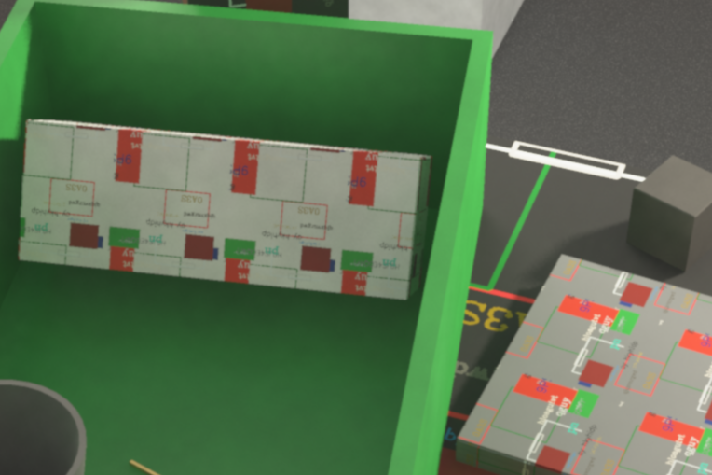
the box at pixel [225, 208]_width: 7.3 cm
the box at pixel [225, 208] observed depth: 89.1 cm
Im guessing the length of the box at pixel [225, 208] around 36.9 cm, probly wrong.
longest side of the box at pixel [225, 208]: 21.1 cm
